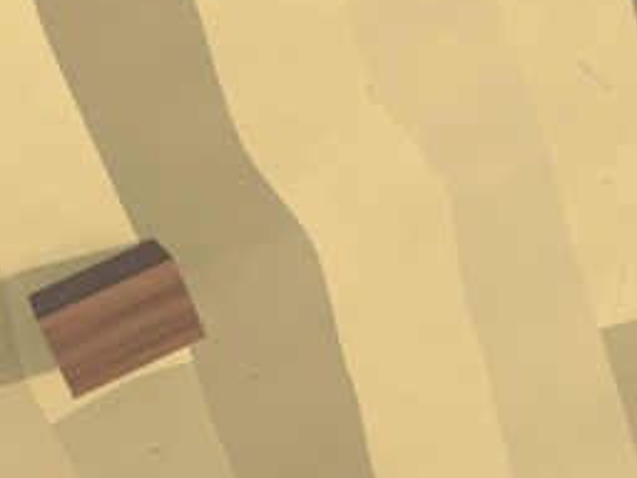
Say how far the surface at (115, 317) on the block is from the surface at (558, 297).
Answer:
It's about 12.4 centimeters.
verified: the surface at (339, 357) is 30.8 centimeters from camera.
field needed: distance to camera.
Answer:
That's 30.8 centimeters.
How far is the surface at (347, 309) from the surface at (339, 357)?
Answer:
Straight line: 1.2 centimeters.
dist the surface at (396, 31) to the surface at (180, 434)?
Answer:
I get 11.2 centimeters.
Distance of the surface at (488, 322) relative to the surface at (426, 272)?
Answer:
2.3 centimeters
